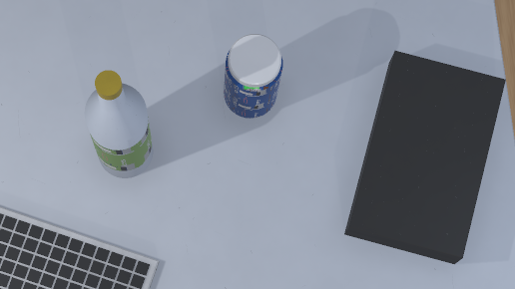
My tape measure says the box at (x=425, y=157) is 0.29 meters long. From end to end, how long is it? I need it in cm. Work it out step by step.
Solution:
Physical span = 29.0 cm (from the question)
There's nothing to calculate: the length is 29.0 cm.
